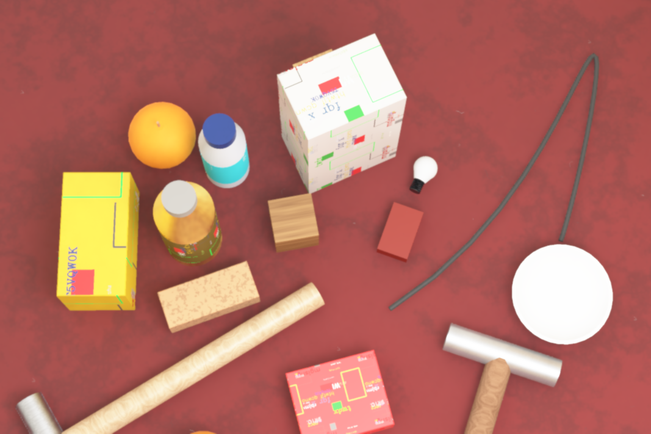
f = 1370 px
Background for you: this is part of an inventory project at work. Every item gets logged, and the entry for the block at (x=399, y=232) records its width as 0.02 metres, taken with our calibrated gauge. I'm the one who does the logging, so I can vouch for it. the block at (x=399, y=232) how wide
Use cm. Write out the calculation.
Physical span = 2.0 cm (as stated)
No estimate is needed, so the answer is 2.0 cm.
